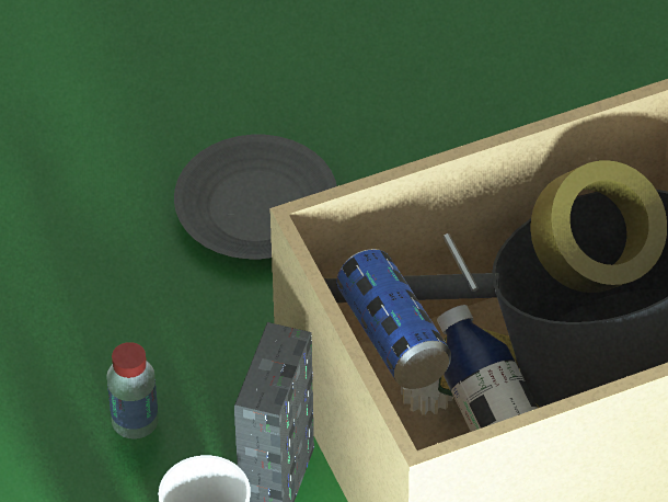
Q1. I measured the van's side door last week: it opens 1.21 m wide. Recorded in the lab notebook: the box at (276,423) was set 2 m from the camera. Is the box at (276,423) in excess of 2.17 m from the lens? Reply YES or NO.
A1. NO

